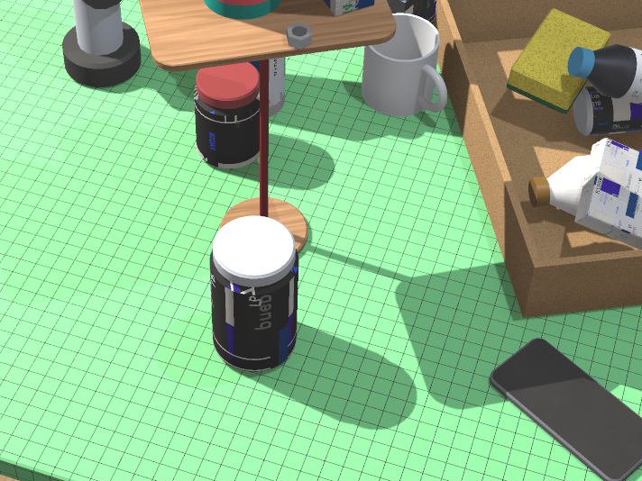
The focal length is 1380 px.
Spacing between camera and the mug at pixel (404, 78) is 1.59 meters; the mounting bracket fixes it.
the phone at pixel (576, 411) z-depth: 1.36 meters.
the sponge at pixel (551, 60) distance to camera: 1.57 meters.
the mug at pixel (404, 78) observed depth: 1.59 meters.
